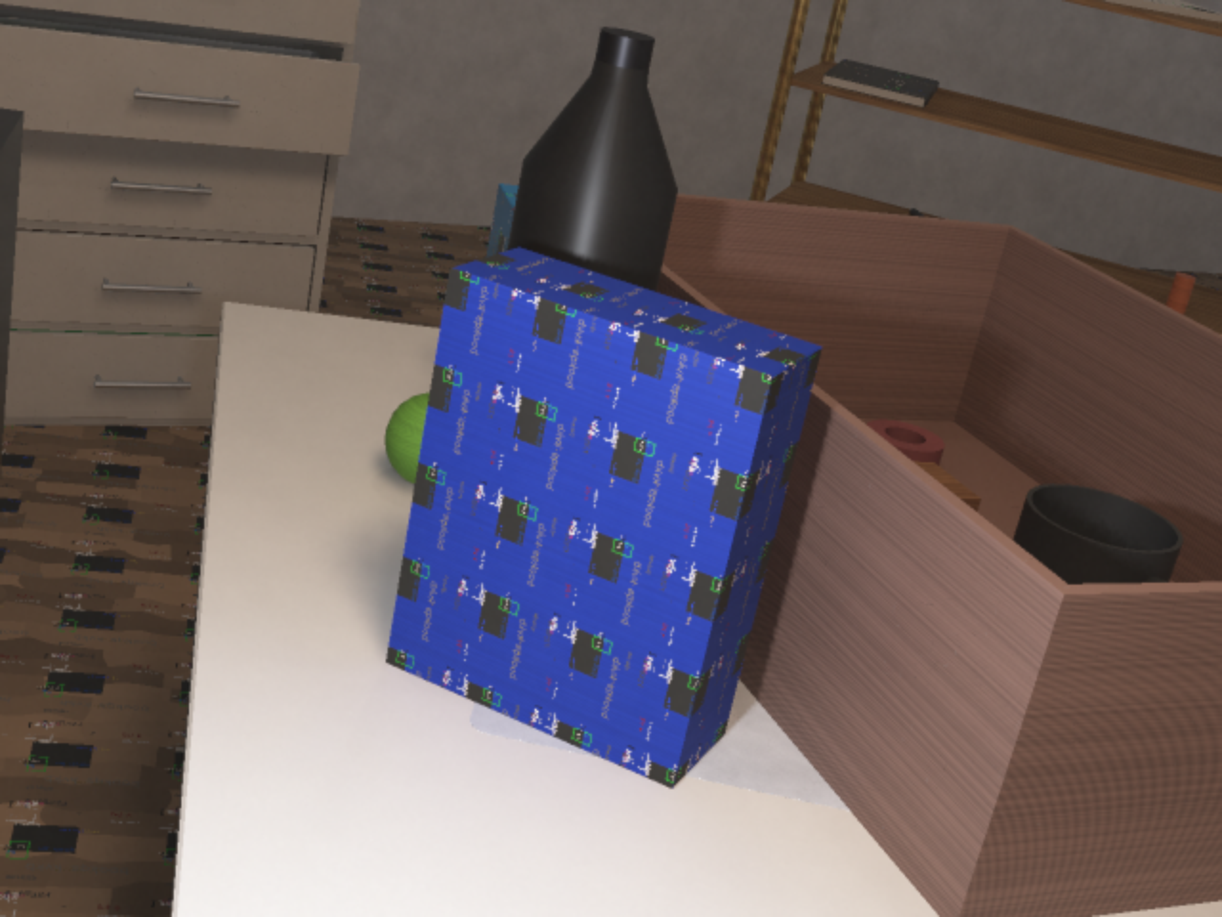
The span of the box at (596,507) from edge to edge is 17.6 cm.
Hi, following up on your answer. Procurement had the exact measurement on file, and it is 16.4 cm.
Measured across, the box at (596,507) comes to 16.4 cm.
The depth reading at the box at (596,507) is 74.3 cm.
